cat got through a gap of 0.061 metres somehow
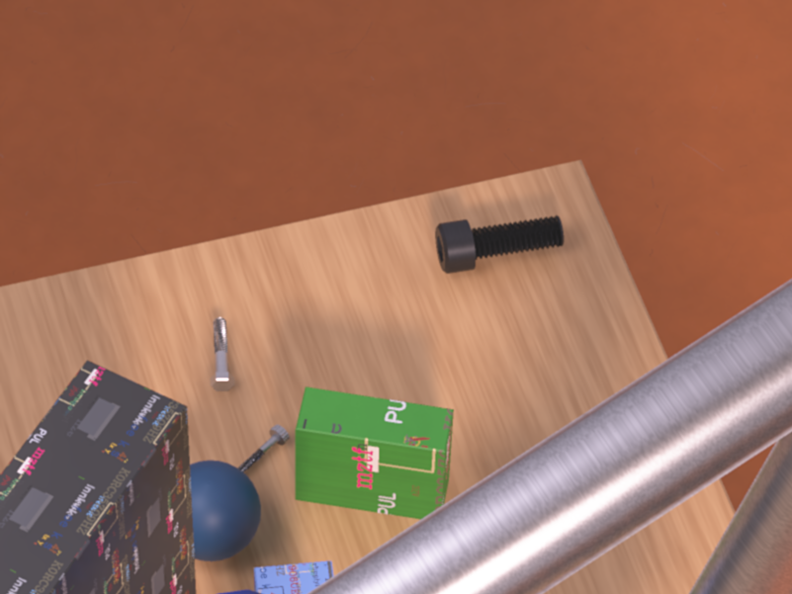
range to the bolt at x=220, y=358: 1.88 metres
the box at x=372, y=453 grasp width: 0.09 metres
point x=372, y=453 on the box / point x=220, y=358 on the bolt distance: 0.14 metres
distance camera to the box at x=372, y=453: 1.78 metres
